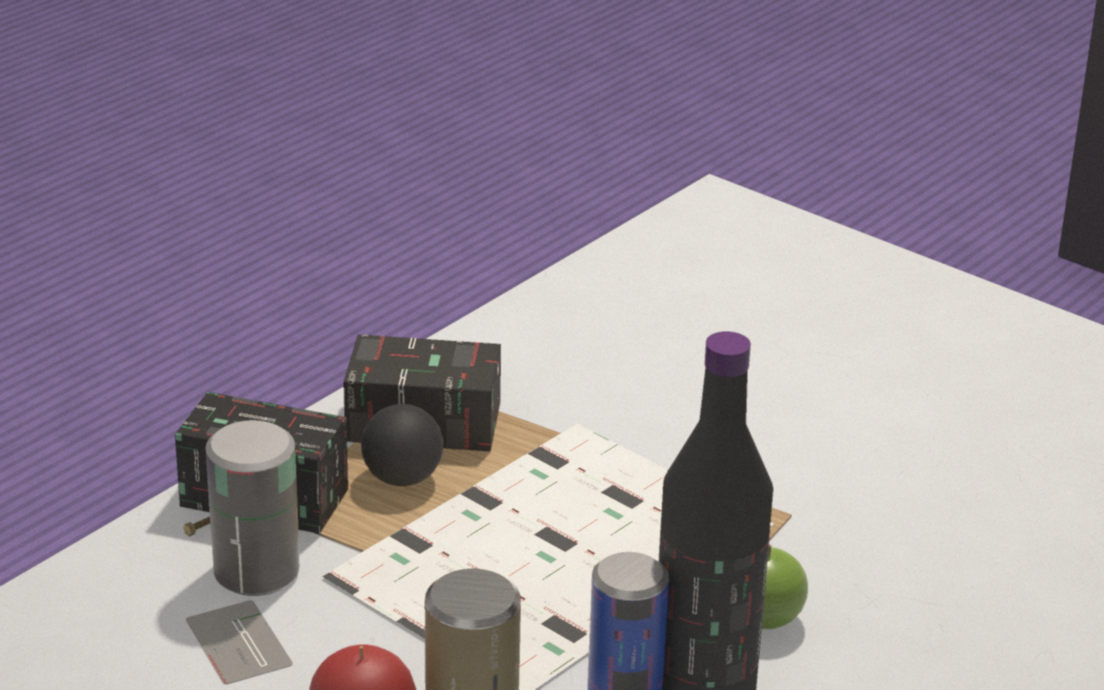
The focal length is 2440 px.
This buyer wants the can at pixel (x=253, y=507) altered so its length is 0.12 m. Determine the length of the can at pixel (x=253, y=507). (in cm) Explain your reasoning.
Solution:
Distance ≈ 184.1 cm
Edges: (249, 421), (256, 595)
Span in pixels = √((256 - 249)² + (595 - 421)²) = 174 px
Actual span = distance · span in pixels / focal length = 184.1 · 174 / 2440 = 13.1 cm
